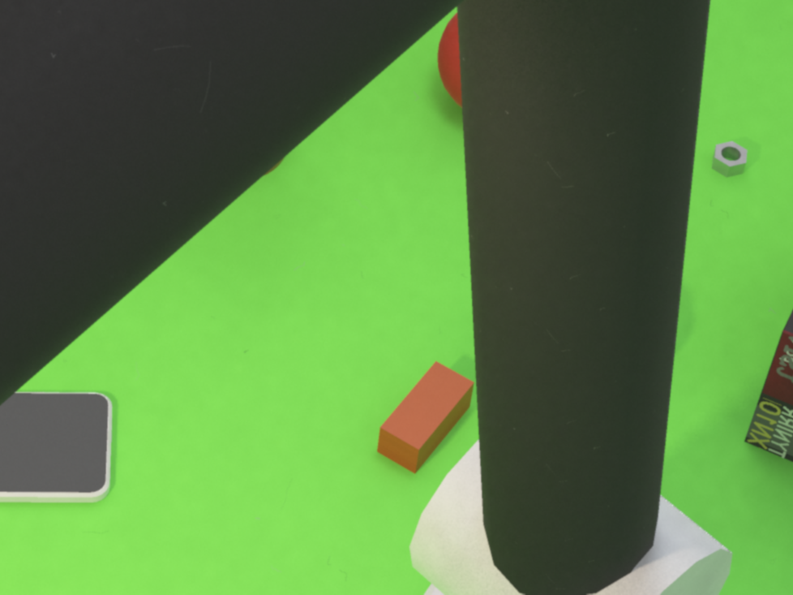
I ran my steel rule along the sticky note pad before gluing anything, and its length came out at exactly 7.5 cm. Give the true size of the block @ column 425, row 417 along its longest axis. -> It comes to about 6.2 cm.
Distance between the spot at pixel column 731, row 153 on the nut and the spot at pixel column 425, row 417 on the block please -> It comes to 30.2 cm.
